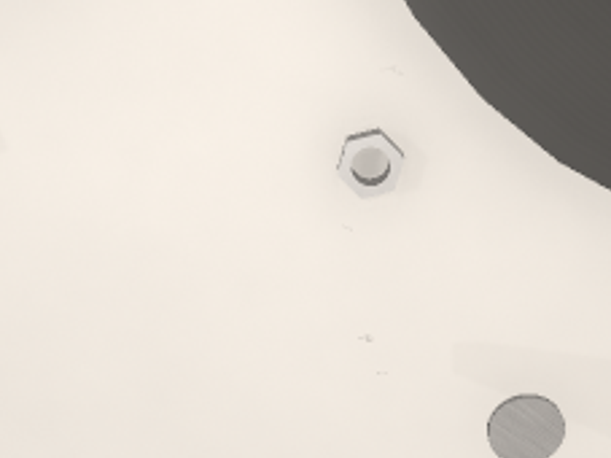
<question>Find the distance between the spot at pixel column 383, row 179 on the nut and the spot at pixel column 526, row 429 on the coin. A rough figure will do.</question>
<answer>~7 centimeters</answer>
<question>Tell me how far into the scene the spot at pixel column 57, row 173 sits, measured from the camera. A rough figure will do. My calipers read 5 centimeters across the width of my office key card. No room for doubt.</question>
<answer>~18 centimeters</answer>
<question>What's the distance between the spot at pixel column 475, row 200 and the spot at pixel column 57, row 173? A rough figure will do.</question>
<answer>~9 centimeters</answer>
